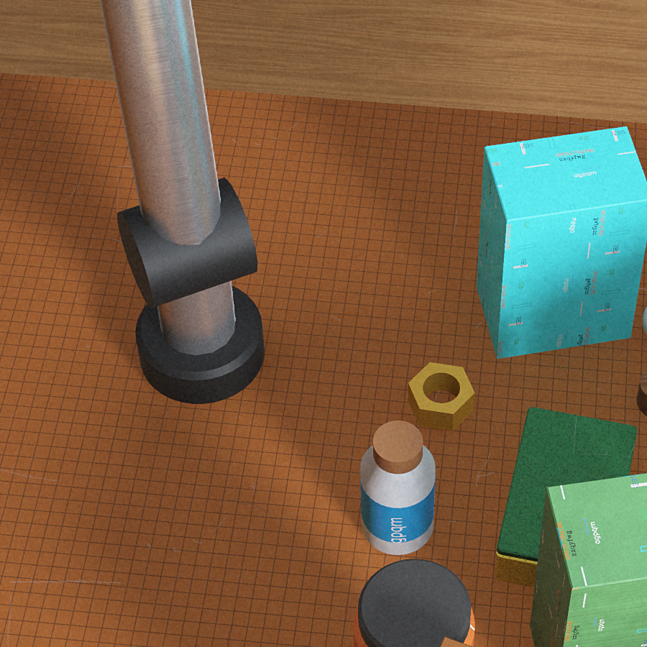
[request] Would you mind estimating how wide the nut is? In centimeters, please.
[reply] roughly 4.3 cm
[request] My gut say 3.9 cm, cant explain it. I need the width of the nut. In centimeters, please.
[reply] Maybe 4.3 cm.
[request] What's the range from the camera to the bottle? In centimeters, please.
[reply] Roughly 114.5 cm.
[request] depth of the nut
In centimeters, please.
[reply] Its depth is about 126.9 cm.
